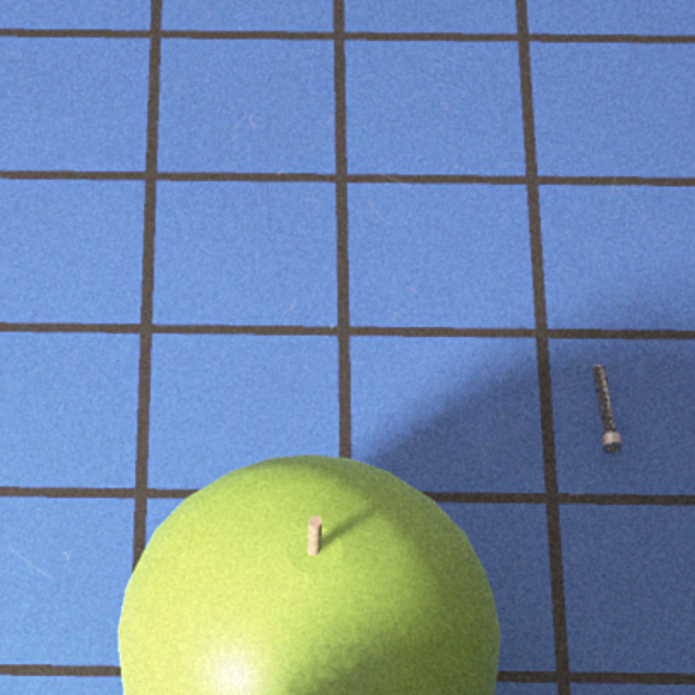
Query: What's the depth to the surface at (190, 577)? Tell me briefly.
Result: Roughly 590 millimetres.
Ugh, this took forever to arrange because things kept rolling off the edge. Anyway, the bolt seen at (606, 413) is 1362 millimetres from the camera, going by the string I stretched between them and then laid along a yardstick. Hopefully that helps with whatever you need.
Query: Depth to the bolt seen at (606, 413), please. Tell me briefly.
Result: Depth: 1362 millimetres.
